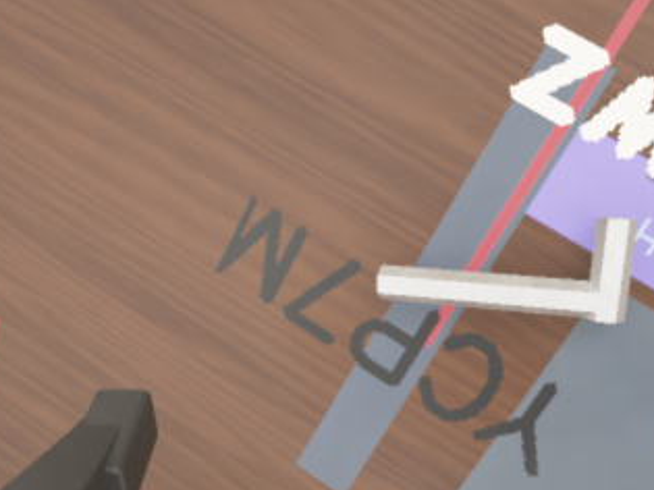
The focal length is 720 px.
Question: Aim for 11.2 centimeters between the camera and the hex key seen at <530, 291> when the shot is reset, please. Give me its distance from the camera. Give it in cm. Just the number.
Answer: 13.7

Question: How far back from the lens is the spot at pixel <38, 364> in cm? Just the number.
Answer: 18.3

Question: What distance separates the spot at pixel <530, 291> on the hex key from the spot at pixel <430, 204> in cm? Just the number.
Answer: 2.7

